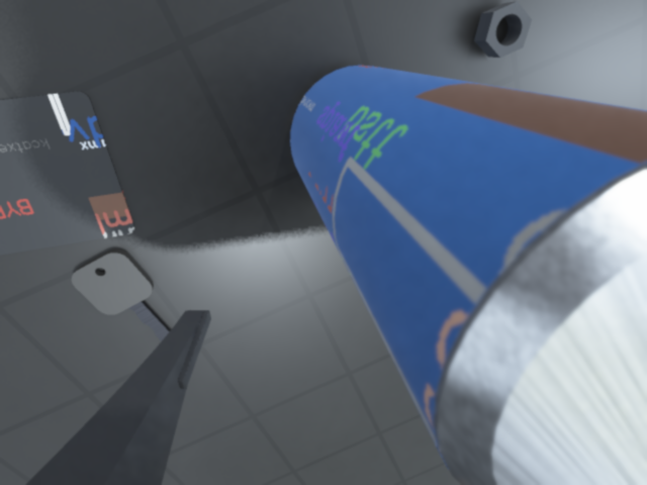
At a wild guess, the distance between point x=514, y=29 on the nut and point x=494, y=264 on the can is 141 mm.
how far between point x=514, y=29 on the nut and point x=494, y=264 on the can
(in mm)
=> About 150 mm apart.
